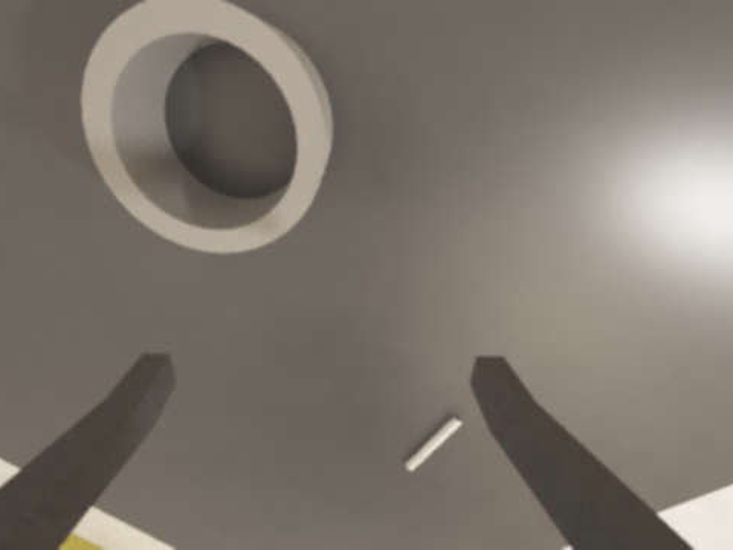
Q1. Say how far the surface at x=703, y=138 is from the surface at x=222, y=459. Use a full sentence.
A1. The straight-line distance between the surface at x=703, y=138 and the surface at x=222, y=459 is 380 mm.

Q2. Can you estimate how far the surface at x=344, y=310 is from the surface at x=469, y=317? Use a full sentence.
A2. The segment joining the surface at x=469, y=317 and the surface at x=344, y=310 has a length of 80 mm.

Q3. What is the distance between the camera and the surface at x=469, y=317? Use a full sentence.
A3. The surface at x=469, y=317 has a depth from the camera of 251 mm.

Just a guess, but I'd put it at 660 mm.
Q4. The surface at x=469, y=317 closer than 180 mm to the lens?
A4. no

